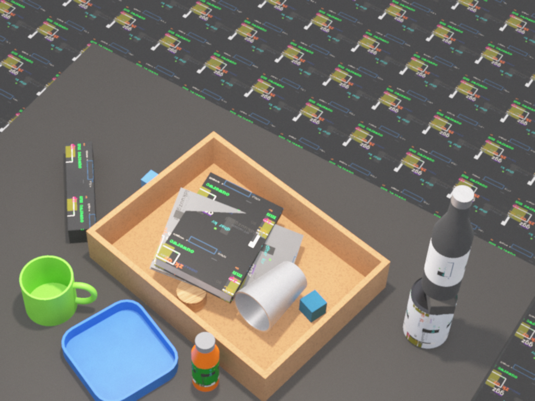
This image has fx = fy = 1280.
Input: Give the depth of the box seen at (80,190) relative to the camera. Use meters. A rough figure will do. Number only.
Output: 2.2
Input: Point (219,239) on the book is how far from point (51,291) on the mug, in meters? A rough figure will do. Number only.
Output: 0.3
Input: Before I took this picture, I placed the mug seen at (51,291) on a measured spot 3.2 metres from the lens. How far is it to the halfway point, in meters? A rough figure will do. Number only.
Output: 1.6
